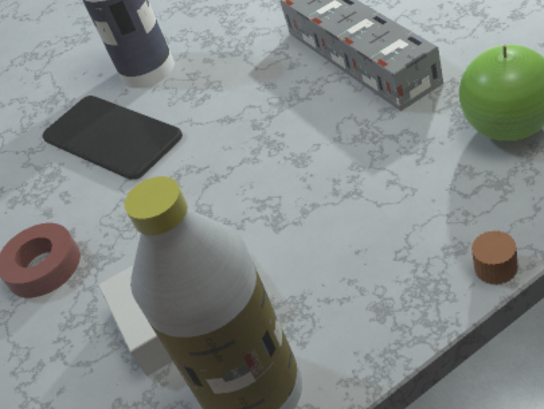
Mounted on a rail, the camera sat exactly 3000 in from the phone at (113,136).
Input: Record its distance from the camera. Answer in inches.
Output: It looks closer to 31 in, so I'd double-check that 3000 in.
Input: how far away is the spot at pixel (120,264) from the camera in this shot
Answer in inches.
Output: 26.8 in
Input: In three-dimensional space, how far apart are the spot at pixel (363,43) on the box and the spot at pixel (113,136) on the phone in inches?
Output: 9.8 in
